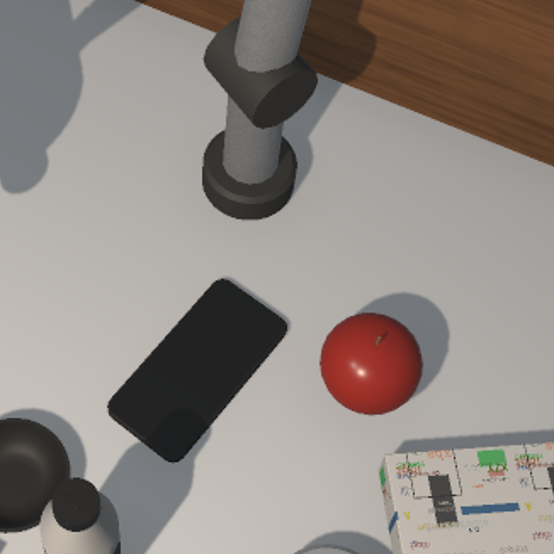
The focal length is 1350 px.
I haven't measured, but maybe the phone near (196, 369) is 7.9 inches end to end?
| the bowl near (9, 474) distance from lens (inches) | 39.3 |
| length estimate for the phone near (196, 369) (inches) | 5.7 |
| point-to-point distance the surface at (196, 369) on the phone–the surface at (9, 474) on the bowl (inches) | 6.4 |
